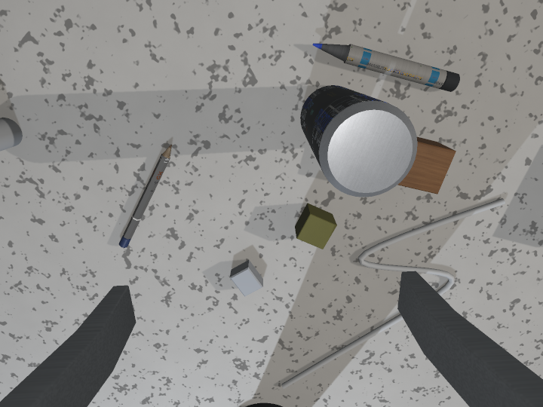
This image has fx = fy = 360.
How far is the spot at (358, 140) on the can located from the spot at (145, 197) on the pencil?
About 21.9 cm apart.
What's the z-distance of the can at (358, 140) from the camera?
The can at (358, 140) sits about 19.1 cm away.
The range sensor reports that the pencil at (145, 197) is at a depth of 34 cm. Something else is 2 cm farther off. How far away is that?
That would be 36 cm.
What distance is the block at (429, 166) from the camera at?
Depth: 29.9 cm.
